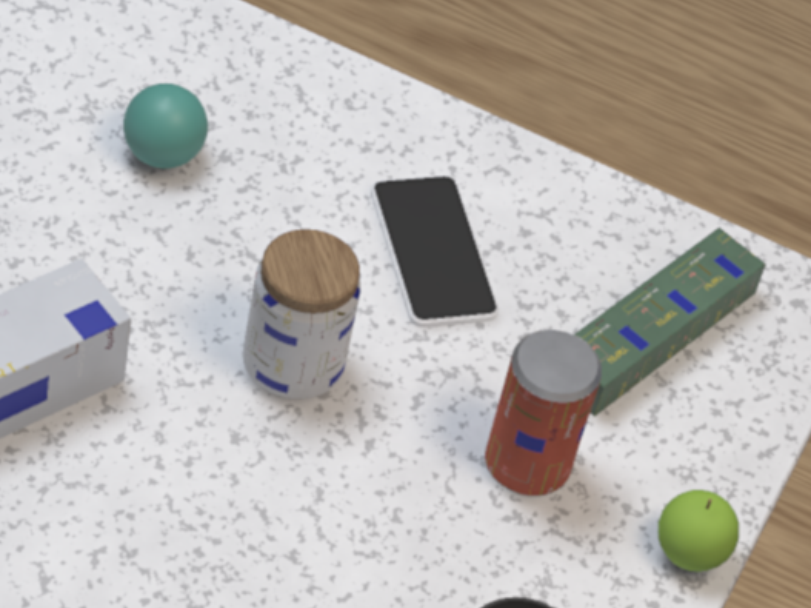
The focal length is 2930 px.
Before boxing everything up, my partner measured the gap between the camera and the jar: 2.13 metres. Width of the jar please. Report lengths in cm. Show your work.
Depth = 213.0 cm (given)
Edge pixels: (250, 303), (353, 324)
Size in the image = √((353 − 250)² + (324 − 303)²) = 105 px
Physical size = depth × size in the image ÷ focal length = 213.0 × 105 ÷ 2930 = 7.6 cm
